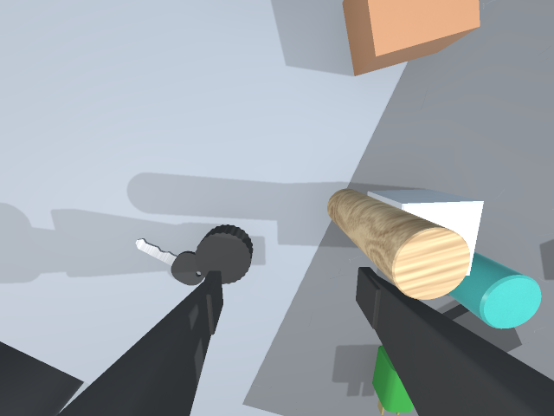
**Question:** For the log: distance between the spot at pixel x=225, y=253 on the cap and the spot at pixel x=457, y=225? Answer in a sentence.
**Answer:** In the real scene, the spot at pixel x=225, y=253 on the cap and the spot at pixel x=457, y=225 are separated by 0.126 meters, point to point.

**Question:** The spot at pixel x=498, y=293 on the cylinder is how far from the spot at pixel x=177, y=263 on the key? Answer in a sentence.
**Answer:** From the spot at pixel x=177, y=263 on the key to the spot at pixel x=498, y=293 on the cylinder it is 0.198 meters.

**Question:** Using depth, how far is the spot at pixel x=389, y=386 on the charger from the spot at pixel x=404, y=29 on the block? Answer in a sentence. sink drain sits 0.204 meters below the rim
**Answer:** A straight line from the spot at pixel x=389, y=386 on the charger to the spot at pixel x=404, y=29 on the block would be 0.217 meters long.

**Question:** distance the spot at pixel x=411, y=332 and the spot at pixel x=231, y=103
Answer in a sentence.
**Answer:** The segment joining the spot at pixel x=411, y=332 and the spot at pixel x=231, y=103 has a length of 0.14 meters.

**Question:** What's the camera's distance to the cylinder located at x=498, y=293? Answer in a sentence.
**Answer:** The range from the camera to the cylinder located at x=498, y=293 is 0.129 meters.

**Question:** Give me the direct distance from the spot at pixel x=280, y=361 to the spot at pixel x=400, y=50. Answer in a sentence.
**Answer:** The spot at pixel x=280, y=361 and the spot at pixel x=400, y=50 are 0.217 meters apart.

